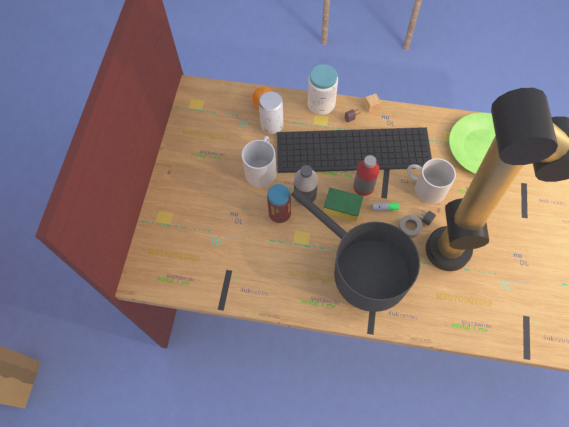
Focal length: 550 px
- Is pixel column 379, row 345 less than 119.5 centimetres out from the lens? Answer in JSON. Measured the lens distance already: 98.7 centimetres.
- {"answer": true}
